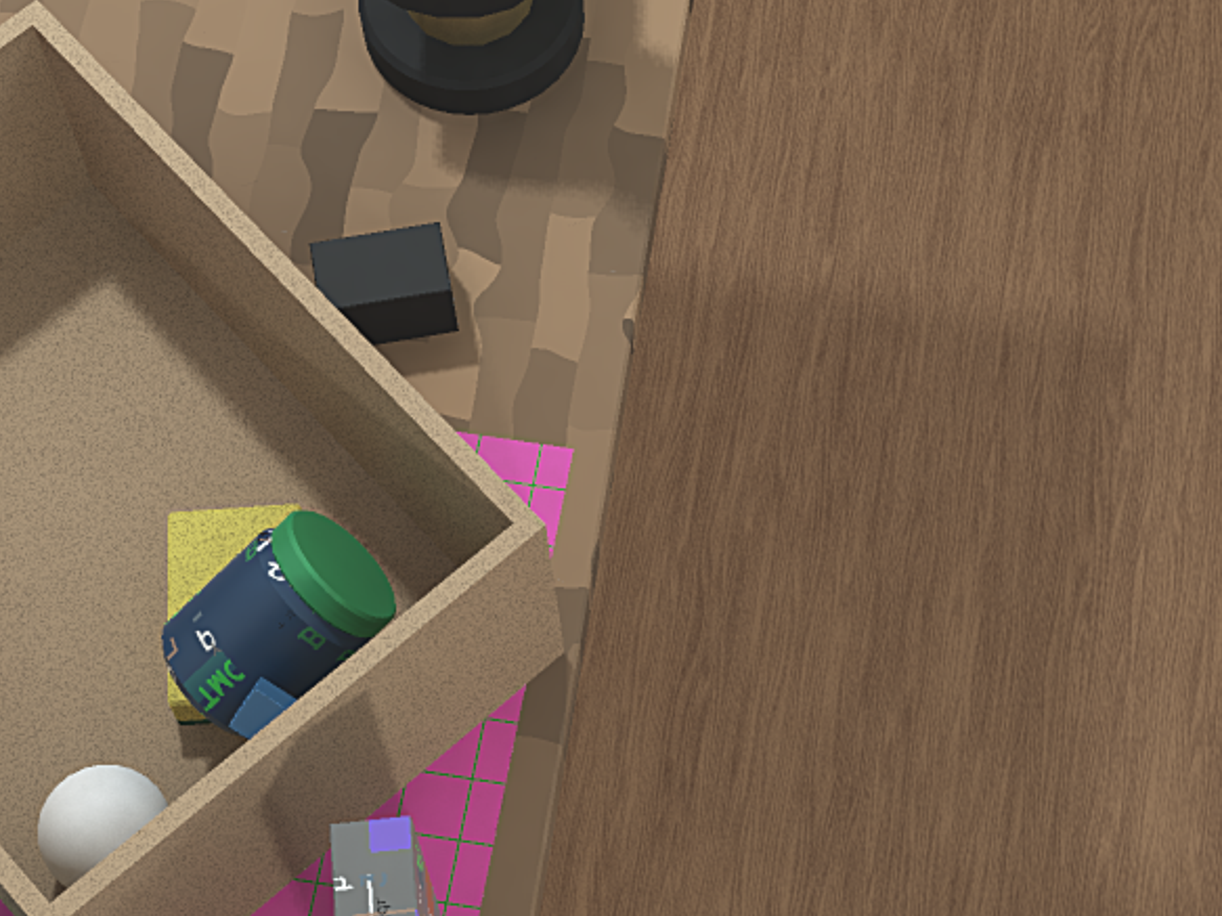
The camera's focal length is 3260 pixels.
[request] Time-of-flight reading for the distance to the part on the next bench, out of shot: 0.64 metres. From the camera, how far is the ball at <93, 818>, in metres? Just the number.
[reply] 1.6
